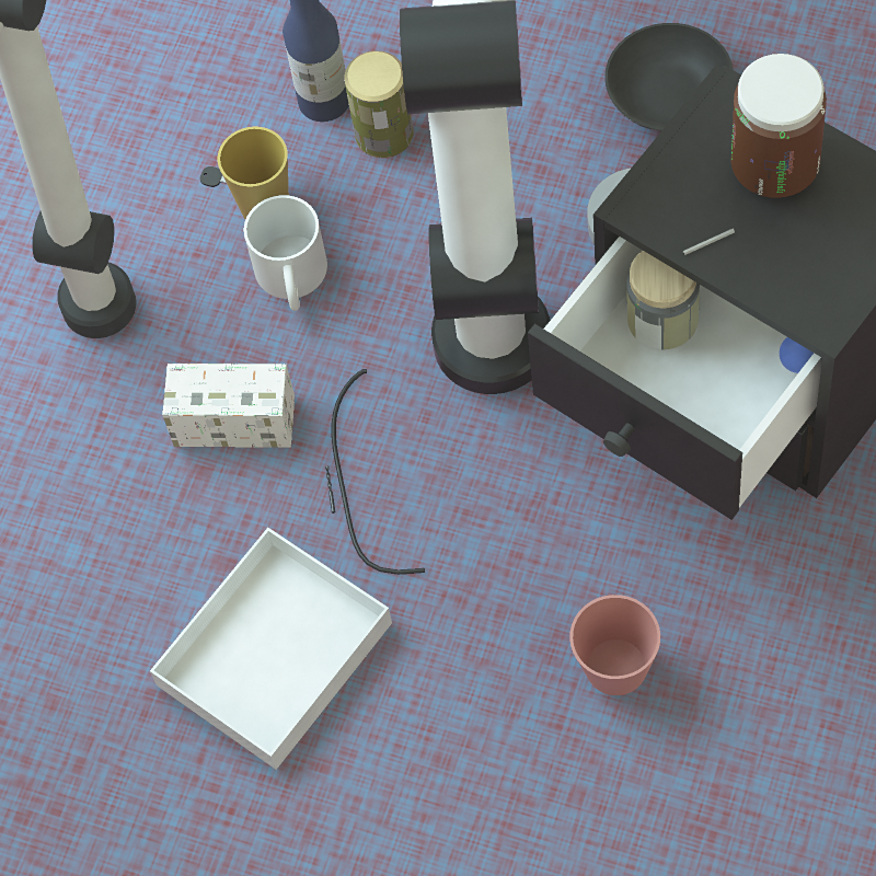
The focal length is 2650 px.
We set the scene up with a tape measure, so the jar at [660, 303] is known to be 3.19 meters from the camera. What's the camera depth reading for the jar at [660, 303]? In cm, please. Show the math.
Depth ≈ 319.0 cm, as given
No estimate is needed, so the answer is 319.0 cm.
